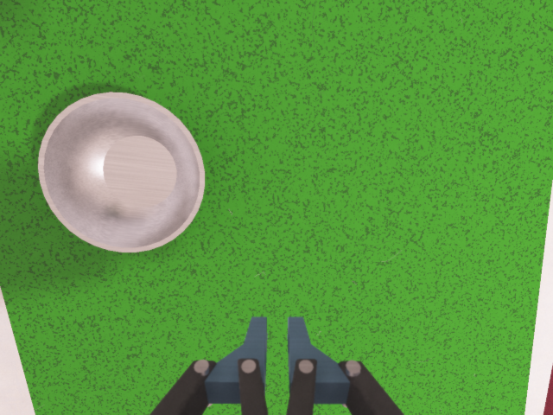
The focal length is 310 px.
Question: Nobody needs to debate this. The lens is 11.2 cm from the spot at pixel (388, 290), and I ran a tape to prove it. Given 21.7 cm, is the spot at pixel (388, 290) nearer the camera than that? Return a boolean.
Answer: true

